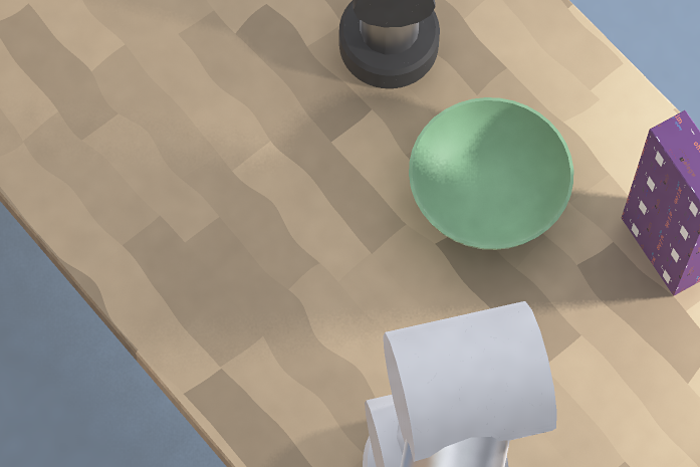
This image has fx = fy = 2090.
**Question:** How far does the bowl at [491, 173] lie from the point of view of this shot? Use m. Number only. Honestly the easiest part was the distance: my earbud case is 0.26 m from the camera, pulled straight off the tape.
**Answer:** 1.92

